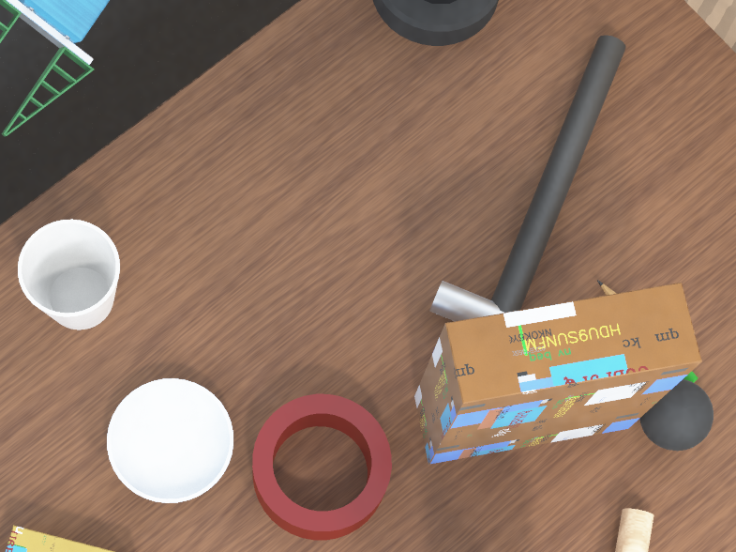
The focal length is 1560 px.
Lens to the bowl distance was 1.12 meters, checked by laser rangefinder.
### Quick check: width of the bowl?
0.09 meters

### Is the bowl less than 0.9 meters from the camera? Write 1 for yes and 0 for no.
0

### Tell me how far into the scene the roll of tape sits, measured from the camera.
1.1 meters

